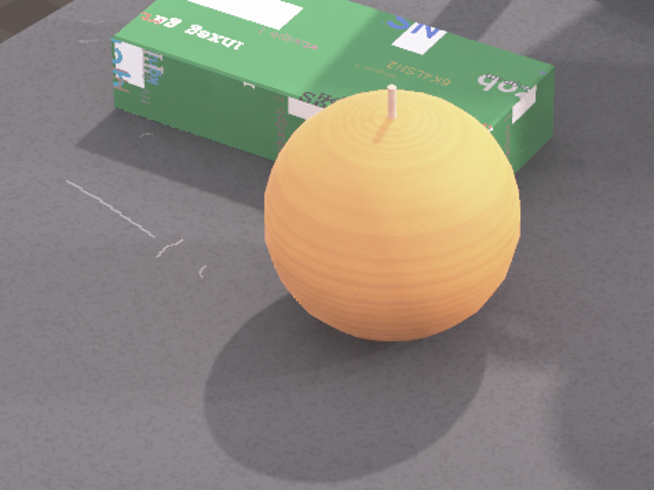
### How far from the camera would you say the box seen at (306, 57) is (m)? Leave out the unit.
1.285

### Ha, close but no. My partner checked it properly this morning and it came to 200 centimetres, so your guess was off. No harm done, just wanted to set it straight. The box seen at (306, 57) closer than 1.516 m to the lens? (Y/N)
N.

